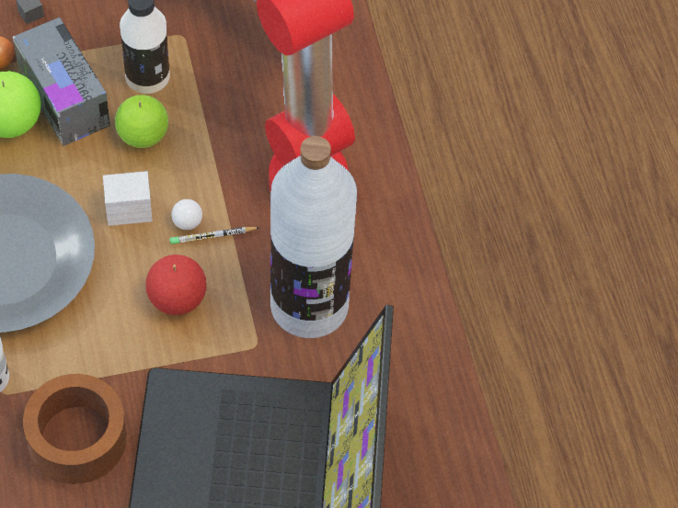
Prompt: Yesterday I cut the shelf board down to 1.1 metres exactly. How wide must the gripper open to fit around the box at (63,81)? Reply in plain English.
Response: The span of the box at (63,81) from edge to edge is 0.07 metres.

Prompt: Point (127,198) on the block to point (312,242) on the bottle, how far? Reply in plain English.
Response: Between point (127,198) on the block and point (312,242) on the bottle, the distance is 0.3 metres.

